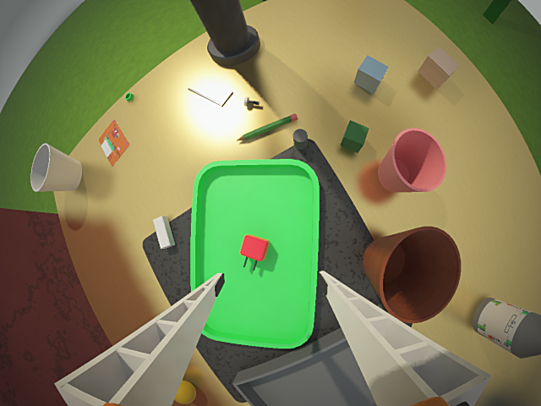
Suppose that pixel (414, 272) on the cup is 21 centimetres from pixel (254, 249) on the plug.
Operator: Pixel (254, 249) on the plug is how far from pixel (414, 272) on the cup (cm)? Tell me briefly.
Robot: You said it's 21 centimetres.
